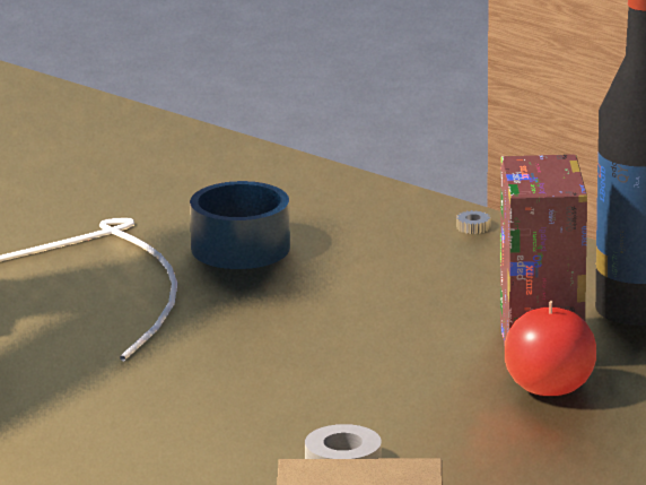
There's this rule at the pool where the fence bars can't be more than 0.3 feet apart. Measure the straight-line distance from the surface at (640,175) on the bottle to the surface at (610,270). It's about 0.3 feet.
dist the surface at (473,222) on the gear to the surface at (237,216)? About 0.7 feet.
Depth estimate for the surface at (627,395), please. 10.1 feet, roughly.
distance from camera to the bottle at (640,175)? About 10.3 feet from the camera.
